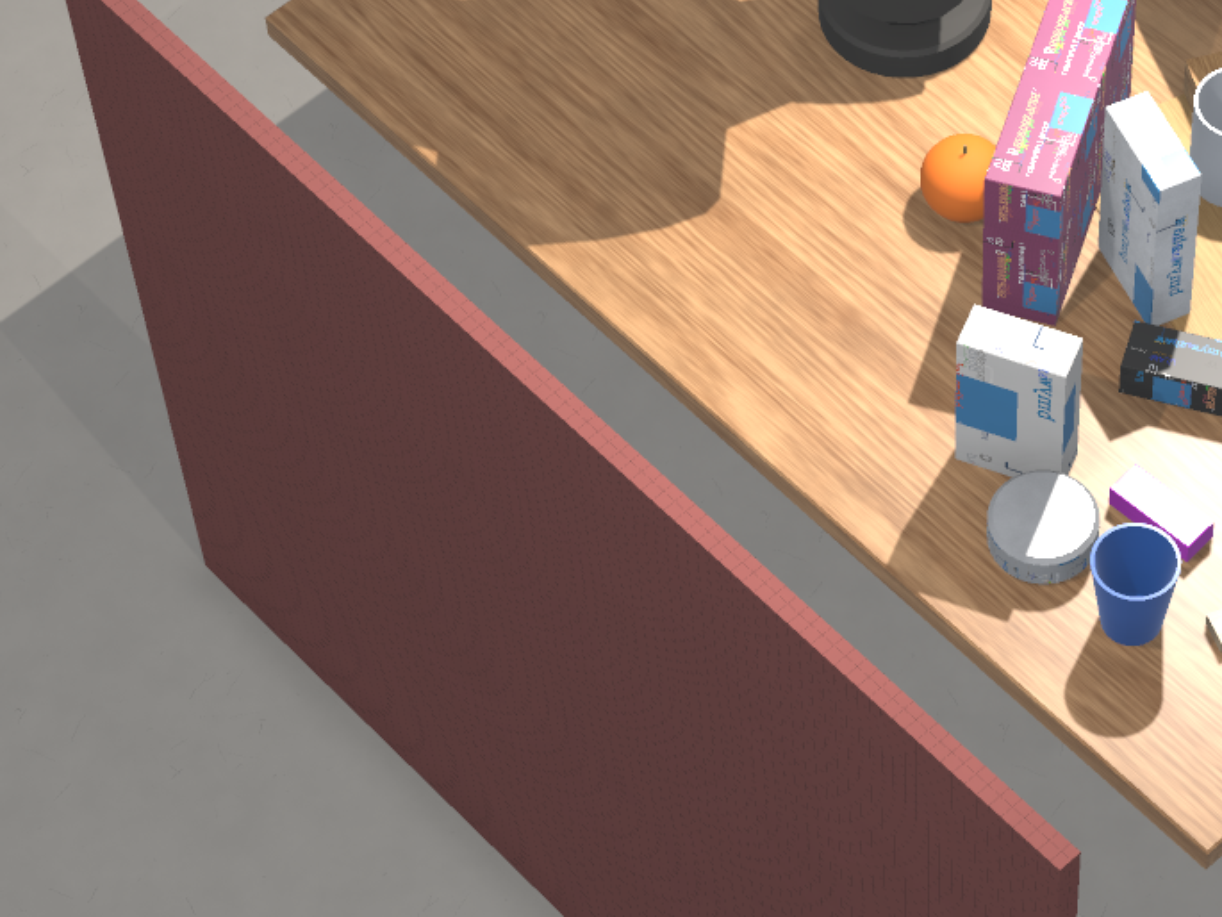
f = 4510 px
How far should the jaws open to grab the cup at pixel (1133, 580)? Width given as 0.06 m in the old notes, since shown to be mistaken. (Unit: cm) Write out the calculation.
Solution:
Distance ≈ 336.9 cm
Edge pixels: (1094, 584), (1174, 584)
Span in pixels = 1174 - 1094 = 80 px
Actual span = distance · span in pixels / focal length = 336.9 · 80 / 4510 = 6.0 cm
